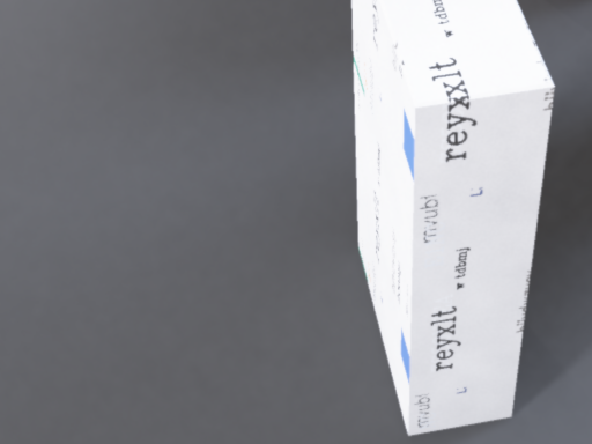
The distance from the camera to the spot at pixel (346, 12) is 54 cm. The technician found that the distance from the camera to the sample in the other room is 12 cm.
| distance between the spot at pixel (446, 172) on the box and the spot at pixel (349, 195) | 16 cm |
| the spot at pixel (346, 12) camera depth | 54 cm |
